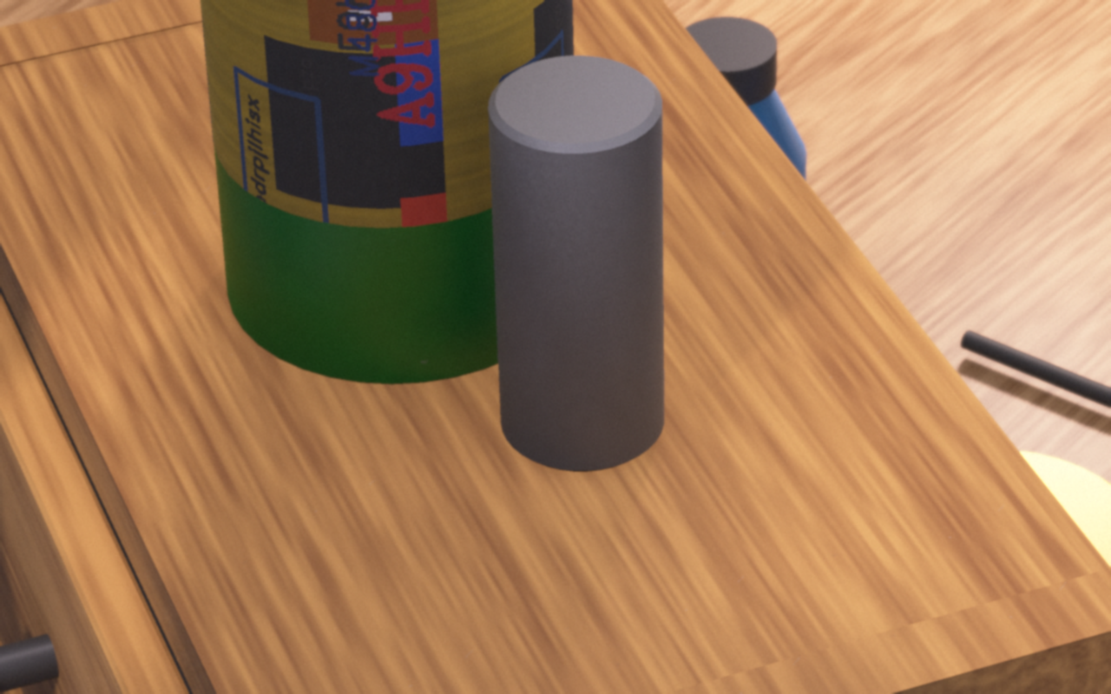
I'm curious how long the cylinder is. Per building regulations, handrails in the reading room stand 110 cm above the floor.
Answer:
I'd put the cylinder at 8.5 cm.
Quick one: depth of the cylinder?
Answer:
I'd estimate 74.7 cm.
